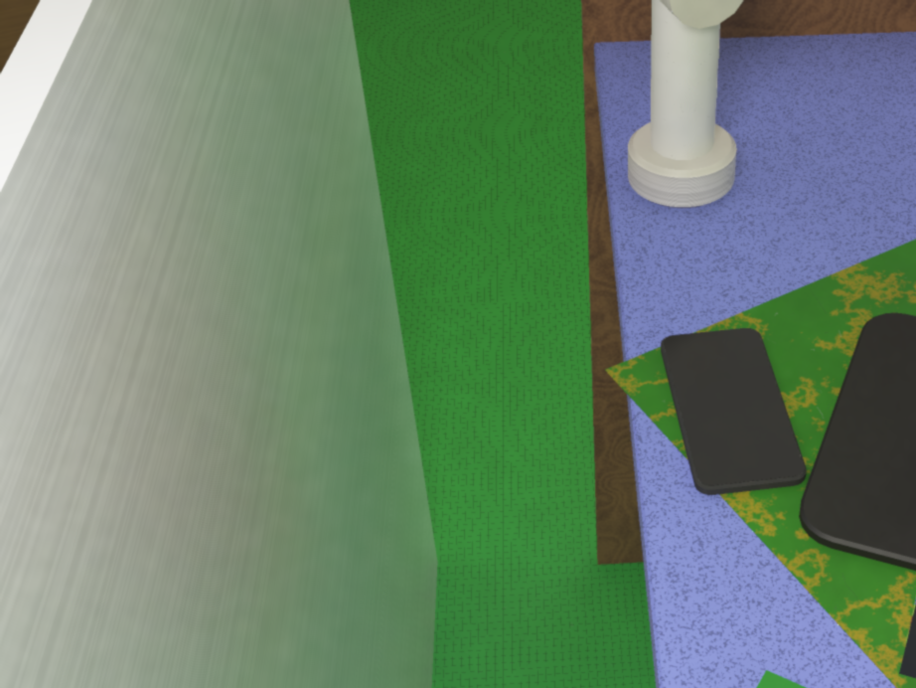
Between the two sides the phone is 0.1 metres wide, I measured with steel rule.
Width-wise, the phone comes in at 0.1 metres.
